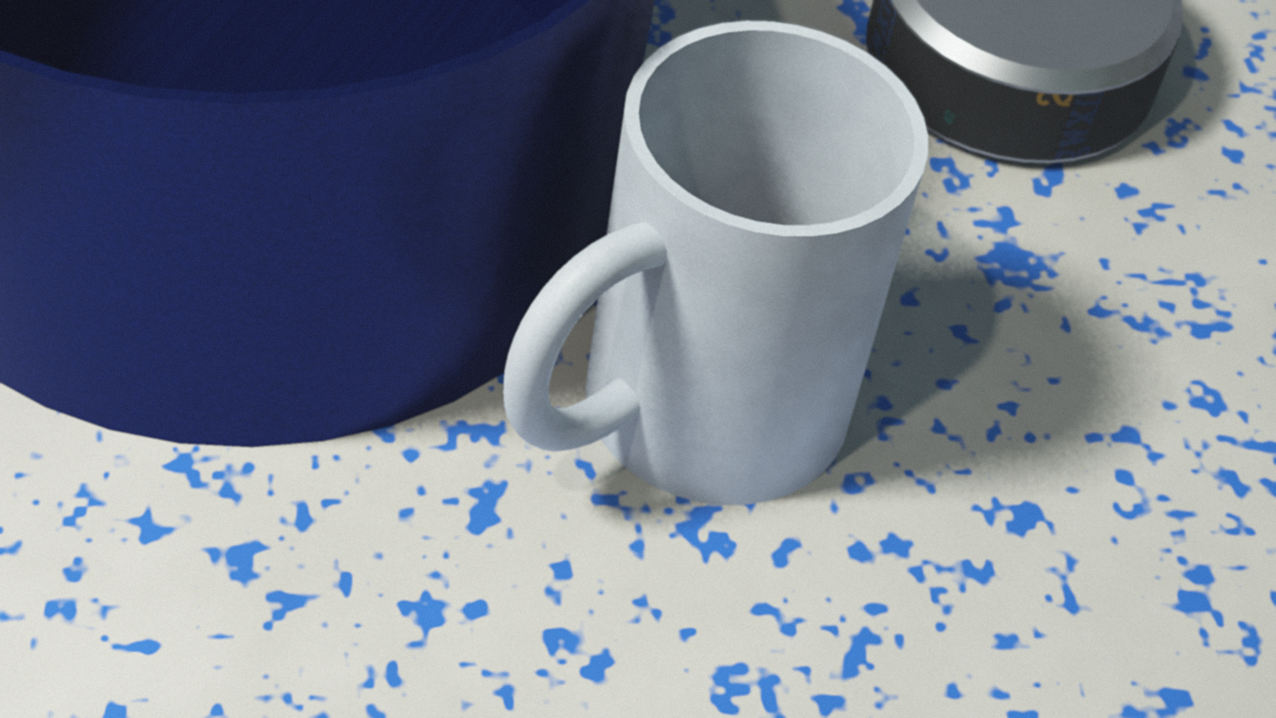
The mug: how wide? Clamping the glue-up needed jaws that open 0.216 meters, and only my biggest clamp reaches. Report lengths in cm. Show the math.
Distance from the camera: about 48.7 cm
Edges: (610, 216), (881, 310)
Size in pixels = sqrt((881 - 610)^2 + (310 - 216)^2) = 287 px
Focal length: about 2190 px
Actual size = distance from the camera * size in pixels / focal length = 48.7 * 287 / 2190 = 6.4 cm
